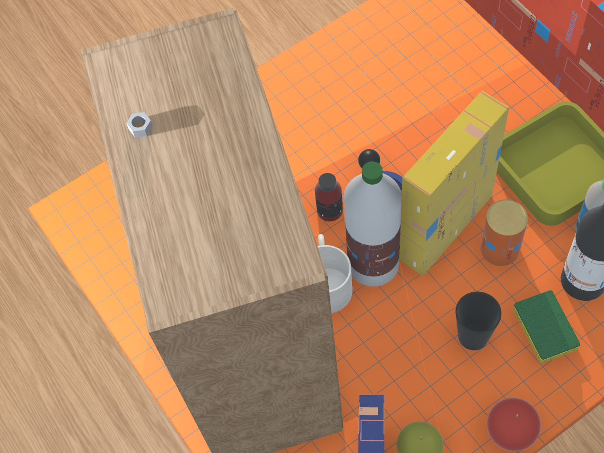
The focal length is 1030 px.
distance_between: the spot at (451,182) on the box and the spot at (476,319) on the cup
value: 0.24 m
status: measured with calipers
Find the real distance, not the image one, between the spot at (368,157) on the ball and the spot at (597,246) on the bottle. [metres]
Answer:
0.41
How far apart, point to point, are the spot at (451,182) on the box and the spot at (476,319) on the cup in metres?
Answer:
0.24
